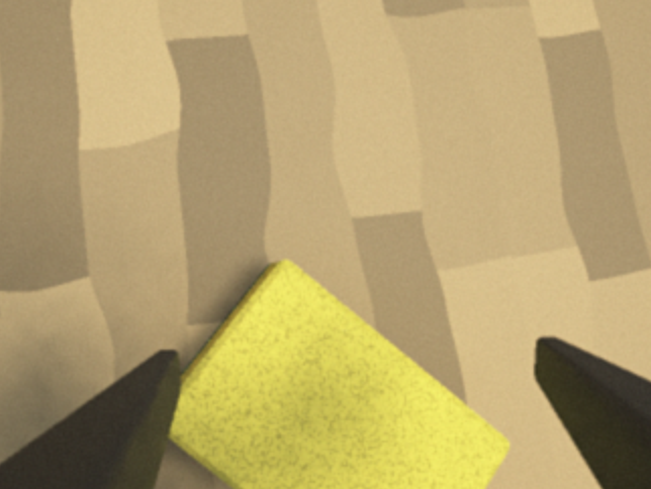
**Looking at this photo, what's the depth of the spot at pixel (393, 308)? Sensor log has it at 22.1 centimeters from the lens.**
22.1 centimeters

